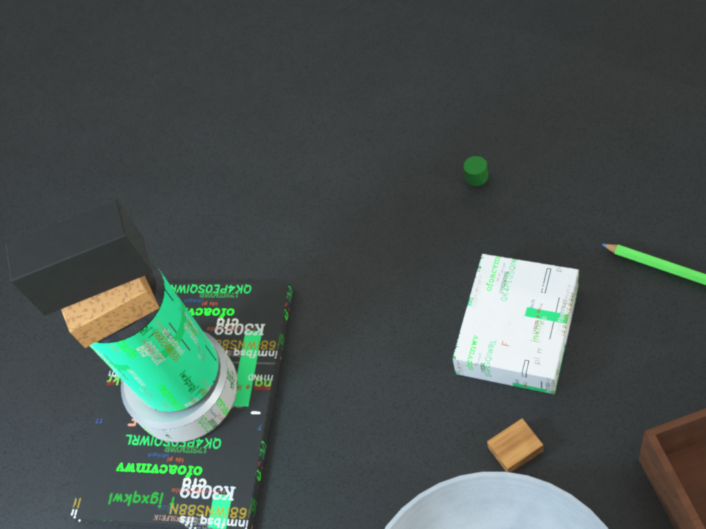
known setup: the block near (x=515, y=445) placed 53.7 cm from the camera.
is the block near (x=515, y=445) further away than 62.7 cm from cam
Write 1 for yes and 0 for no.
0

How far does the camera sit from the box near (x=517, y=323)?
around 56.3 cm

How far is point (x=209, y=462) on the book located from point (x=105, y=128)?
around 31.8 cm

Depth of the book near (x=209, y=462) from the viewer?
around 57.1 cm

